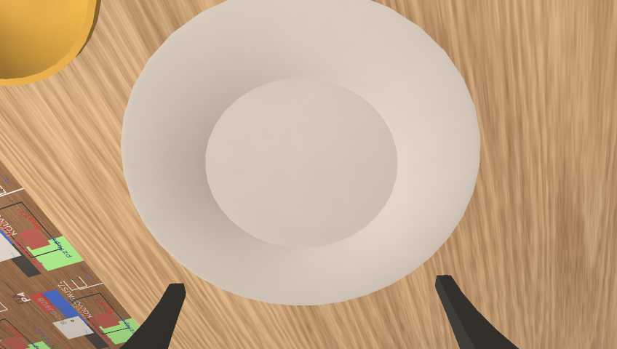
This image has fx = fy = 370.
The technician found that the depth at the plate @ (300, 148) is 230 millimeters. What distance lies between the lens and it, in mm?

According to the information above, 230 millimeters.

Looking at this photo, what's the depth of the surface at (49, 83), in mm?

214 millimeters.

